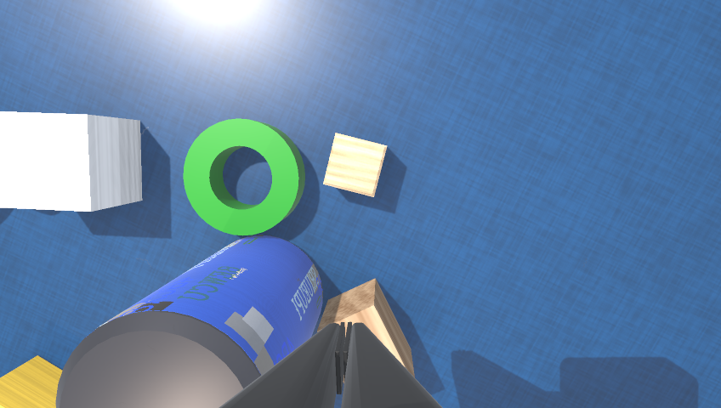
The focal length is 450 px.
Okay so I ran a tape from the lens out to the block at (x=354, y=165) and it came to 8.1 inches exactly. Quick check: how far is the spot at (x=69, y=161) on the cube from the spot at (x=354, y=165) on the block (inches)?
4.9 inches

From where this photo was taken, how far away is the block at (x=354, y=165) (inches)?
8.1 inches

